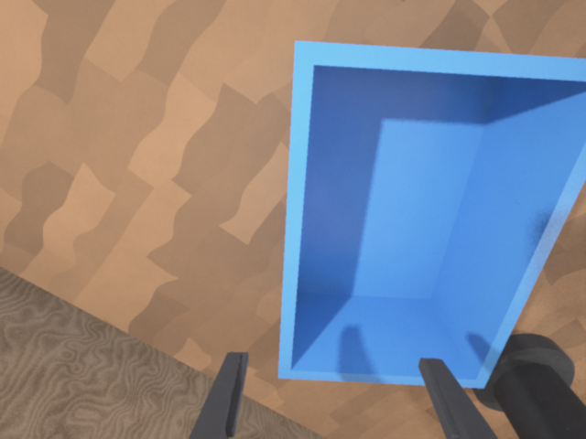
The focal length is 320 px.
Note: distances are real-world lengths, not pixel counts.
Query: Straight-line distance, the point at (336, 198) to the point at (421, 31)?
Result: approximately 0.12 m
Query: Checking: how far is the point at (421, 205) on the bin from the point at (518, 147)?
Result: approximately 0.07 m
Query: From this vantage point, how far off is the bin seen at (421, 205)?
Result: approximately 0.23 m
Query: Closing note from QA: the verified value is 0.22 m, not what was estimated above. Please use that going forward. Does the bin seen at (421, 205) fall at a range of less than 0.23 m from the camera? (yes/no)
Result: yes
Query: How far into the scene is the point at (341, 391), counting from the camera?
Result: approximately 0.31 m
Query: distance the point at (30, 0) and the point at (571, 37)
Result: approximately 0.3 m
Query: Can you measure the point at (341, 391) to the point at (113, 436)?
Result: approximately 0.2 m
